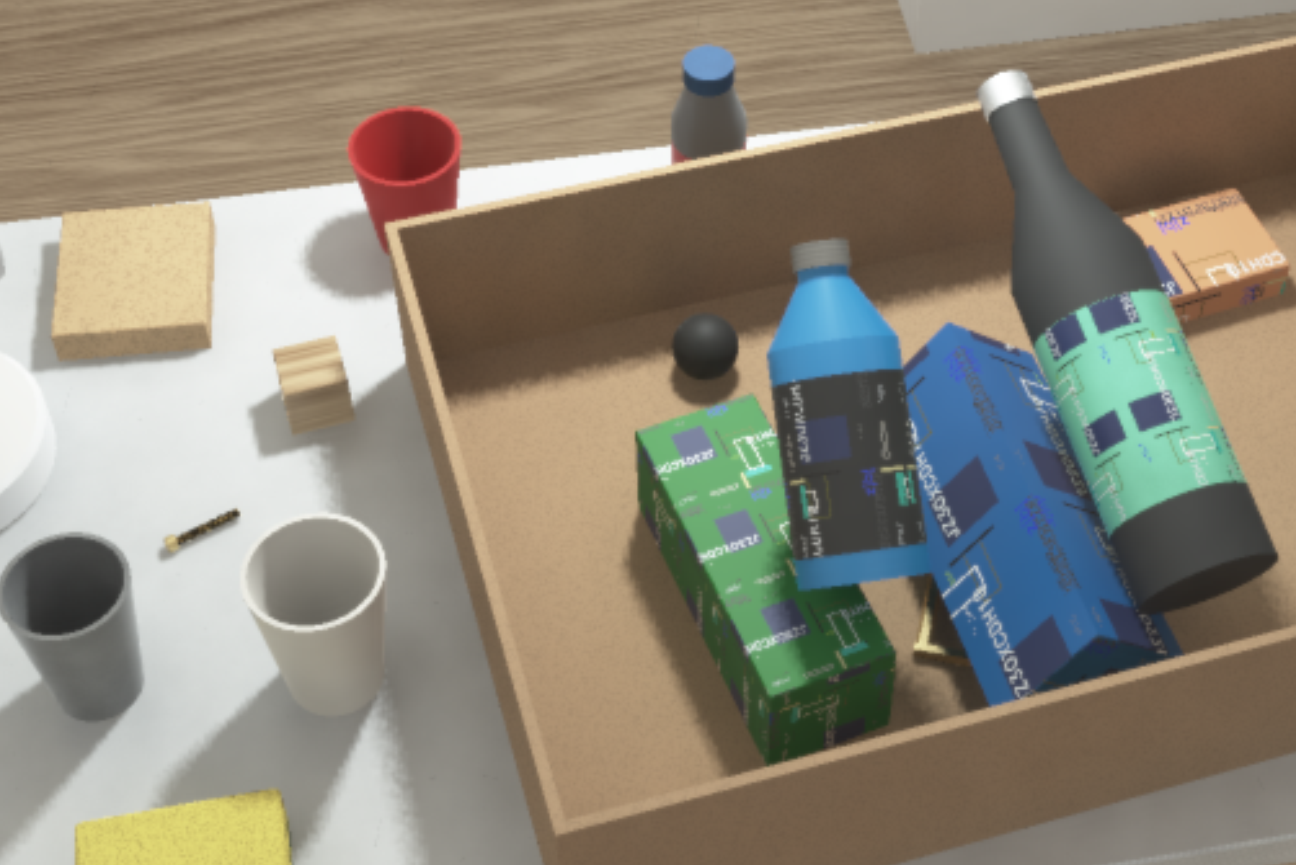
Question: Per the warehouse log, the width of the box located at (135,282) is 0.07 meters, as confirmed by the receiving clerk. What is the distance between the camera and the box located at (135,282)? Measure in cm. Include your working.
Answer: Real span = 7.0 cm (from the question)
Edge pixels: (58, 287), (213, 275)
Span in pixels = sqrt((213 - 58)^2 + (287 - 275)^2) = 155 px
Focal length ≈ 2320 px
Depth = focal length * real span / span in pixels = 2320 * 7.0 / 155 = 104.8 cm
